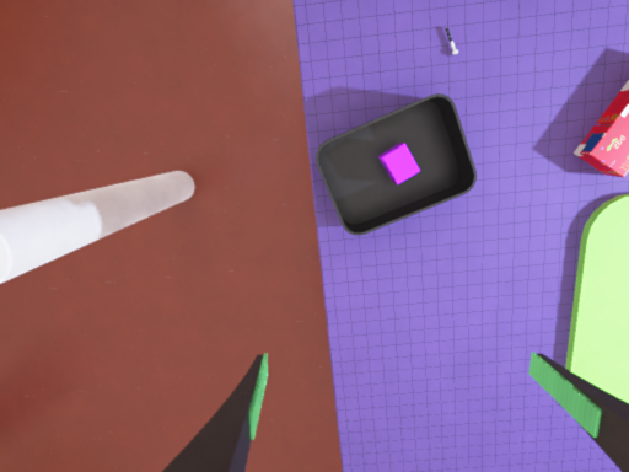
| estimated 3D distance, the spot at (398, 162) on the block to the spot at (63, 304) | 129 cm. |
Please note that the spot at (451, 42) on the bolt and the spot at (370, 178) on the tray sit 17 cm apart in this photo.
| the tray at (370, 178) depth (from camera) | 46 cm. |
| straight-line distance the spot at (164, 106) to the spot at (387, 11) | 87 cm. |
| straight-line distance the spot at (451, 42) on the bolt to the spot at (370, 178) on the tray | 17 cm. |
